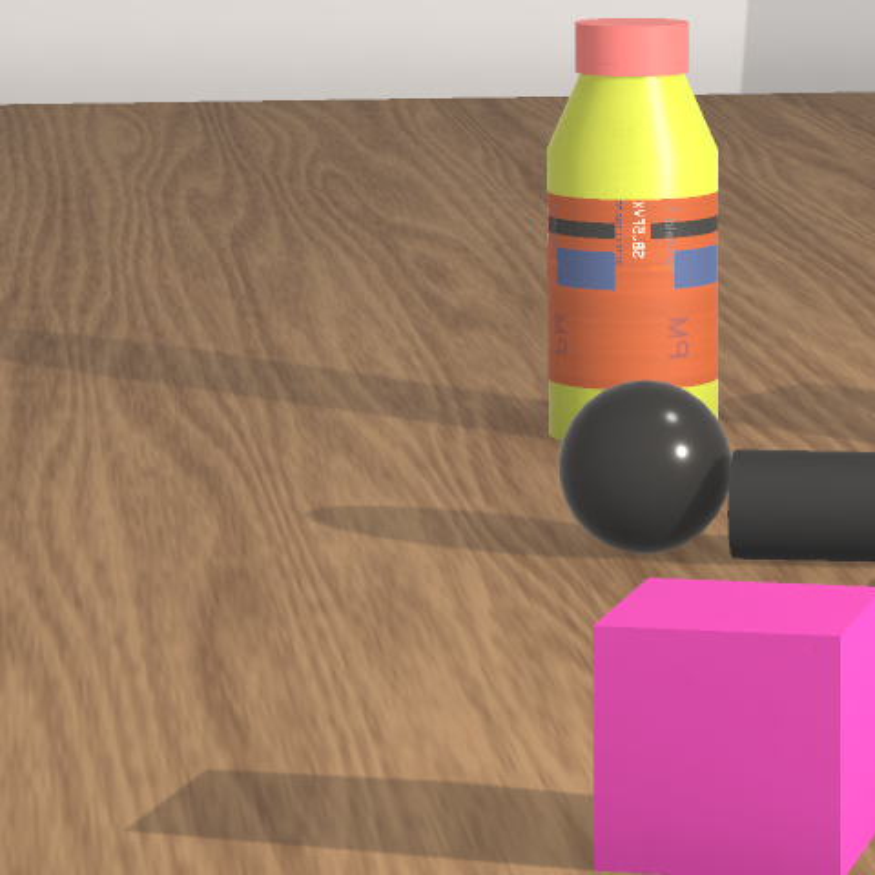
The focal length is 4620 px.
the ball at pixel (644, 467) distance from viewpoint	104.2 centimeters
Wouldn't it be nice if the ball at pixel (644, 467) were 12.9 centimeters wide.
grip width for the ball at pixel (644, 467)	3.9 centimeters
